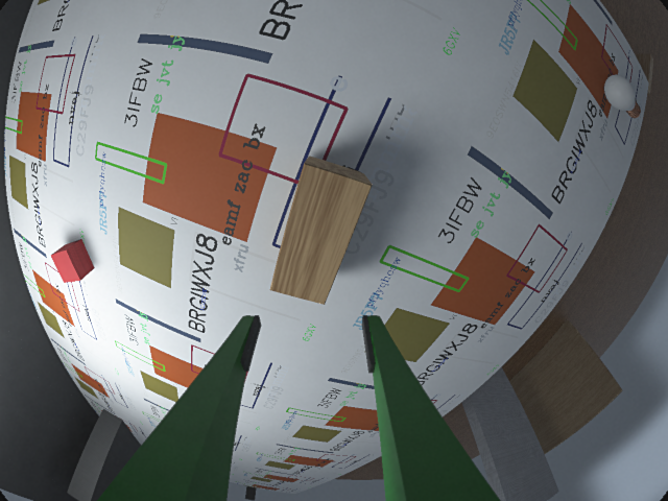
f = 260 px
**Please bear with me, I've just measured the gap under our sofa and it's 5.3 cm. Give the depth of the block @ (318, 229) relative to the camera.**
Seen from the camera, the block @ (318, 229) lies at a depth of 19 cm.

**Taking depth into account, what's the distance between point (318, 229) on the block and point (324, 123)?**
The Euclidean distance from point (318, 229) on the block to point (324, 123) measures 9 cm.

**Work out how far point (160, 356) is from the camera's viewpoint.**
In camera coordinates, point (160, 356) has a depth of 33.8 cm.

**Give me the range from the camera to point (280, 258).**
The distance from the camera to point (280, 258) is 20.1 cm.

